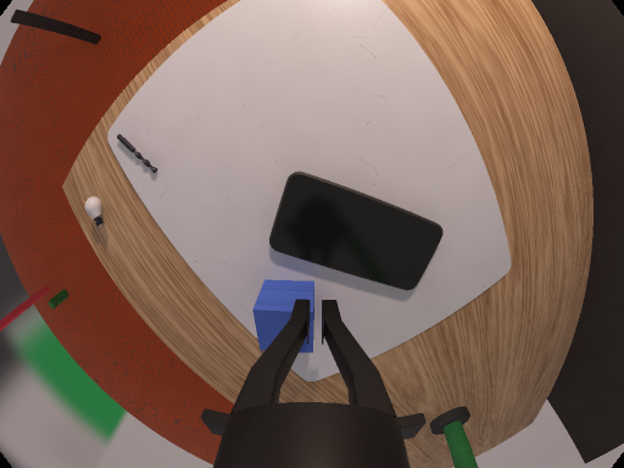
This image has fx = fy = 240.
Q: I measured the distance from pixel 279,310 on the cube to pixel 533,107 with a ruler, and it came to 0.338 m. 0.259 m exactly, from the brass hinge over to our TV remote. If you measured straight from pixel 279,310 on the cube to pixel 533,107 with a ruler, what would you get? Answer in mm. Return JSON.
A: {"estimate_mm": 338}
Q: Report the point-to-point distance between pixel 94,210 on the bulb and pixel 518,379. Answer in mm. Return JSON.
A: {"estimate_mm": 797}
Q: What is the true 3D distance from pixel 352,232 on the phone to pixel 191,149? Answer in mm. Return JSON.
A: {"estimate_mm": 159}
